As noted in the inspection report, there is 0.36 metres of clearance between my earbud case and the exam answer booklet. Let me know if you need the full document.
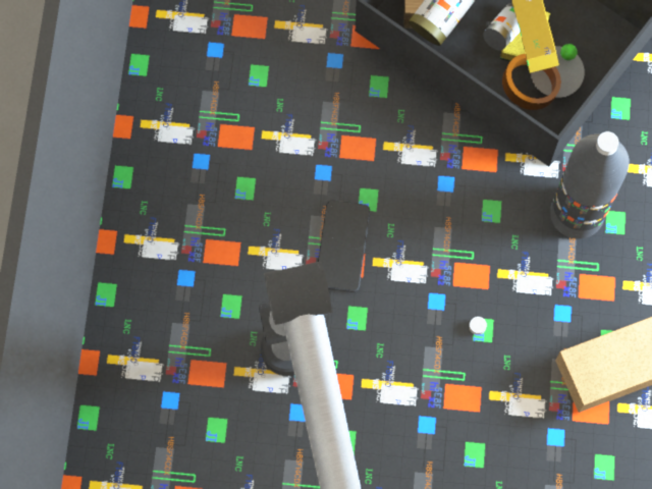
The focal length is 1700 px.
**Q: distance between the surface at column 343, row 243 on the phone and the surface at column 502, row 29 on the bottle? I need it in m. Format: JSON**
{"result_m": 0.4}

